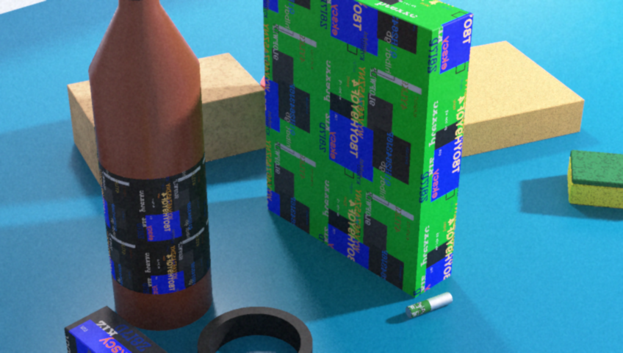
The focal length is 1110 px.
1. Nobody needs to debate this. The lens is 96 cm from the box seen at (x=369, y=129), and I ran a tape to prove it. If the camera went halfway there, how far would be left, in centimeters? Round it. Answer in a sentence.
Going by the figure you gave, it's 48 cm.
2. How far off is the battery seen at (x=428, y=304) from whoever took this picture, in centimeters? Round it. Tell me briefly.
98 cm from the camera.
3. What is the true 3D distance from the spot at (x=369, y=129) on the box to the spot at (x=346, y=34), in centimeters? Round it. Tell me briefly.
Straight line: 9 cm.
